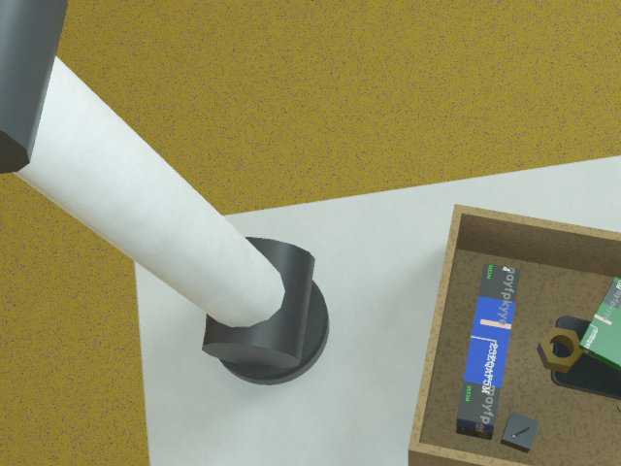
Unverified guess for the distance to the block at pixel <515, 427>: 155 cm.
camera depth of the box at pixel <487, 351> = 111 cm
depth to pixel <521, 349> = 120 cm
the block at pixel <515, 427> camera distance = 114 cm
